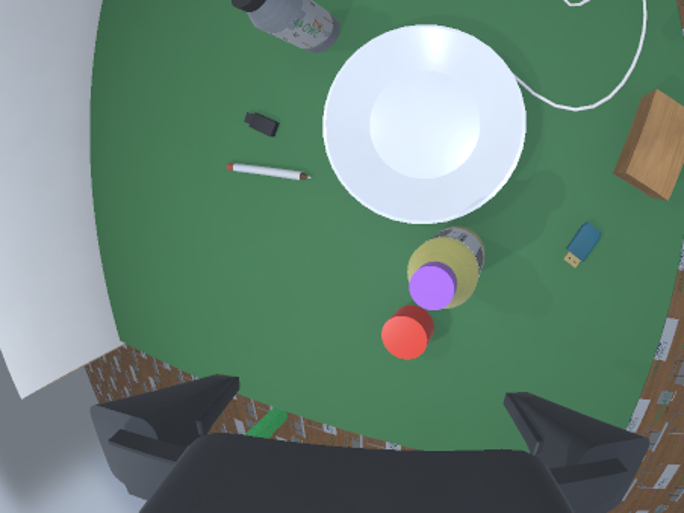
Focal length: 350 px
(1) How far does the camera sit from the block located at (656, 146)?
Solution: 17.6 cm
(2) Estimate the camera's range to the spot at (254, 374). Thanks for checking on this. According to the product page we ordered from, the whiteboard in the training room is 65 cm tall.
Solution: 48 cm
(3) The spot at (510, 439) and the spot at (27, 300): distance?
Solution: 85.9 cm
